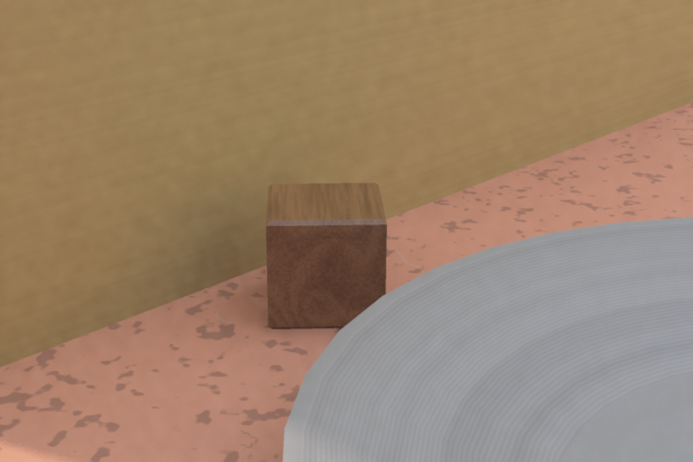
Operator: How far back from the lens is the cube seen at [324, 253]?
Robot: Approximately 0.279 m.
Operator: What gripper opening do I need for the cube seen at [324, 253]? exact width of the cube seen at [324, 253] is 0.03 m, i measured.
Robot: 0.03 m.
